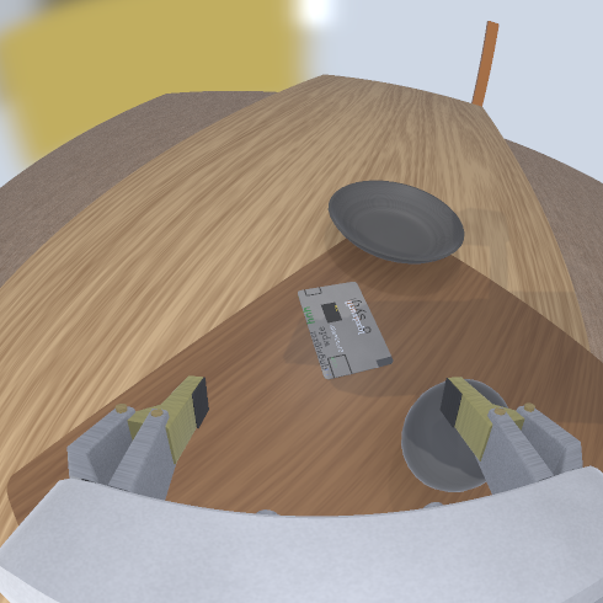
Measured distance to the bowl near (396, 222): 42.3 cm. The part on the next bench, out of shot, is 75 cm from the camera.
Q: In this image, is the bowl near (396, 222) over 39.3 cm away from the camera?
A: yes
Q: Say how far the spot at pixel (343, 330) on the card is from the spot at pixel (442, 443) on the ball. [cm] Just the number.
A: 15.9
